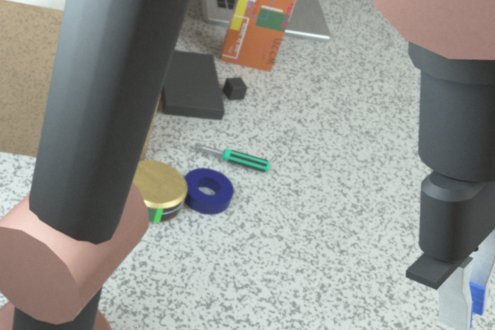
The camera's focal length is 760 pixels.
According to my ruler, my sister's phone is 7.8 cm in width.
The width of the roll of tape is 6.3 cm.
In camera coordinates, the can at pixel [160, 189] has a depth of 94.7 cm.
